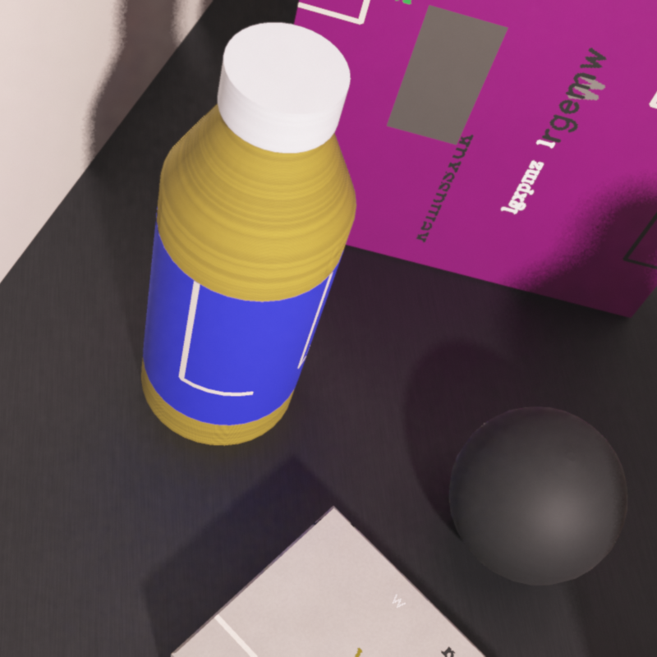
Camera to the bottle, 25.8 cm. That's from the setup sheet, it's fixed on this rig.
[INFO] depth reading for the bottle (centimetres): 25.8
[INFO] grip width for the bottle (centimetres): 5.1
